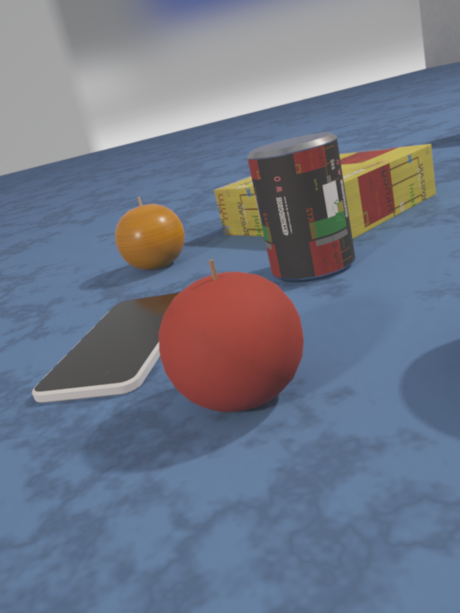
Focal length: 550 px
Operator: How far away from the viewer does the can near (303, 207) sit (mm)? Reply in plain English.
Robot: The camera sees the can near (303, 207) at a depth of 429 mm.
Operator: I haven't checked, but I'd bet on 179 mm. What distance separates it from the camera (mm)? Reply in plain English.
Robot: Along the camera's viewing axis, the can near (303, 207) is 429 mm out.
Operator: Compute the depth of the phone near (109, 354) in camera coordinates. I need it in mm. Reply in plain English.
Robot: The depth of the phone near (109, 354) is 387 mm.
